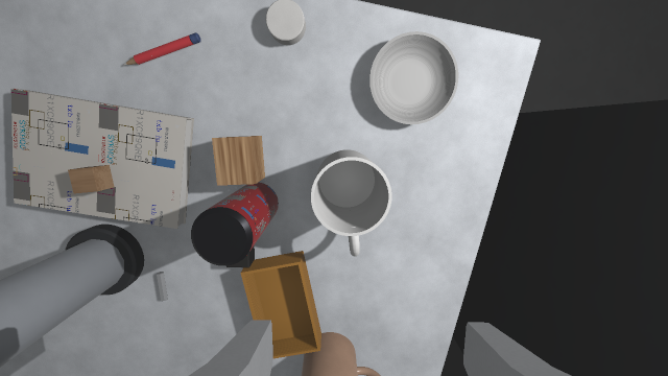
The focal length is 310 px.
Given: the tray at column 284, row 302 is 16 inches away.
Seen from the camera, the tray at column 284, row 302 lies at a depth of 16 inches.
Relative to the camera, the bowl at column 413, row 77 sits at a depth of 13.9 inches.
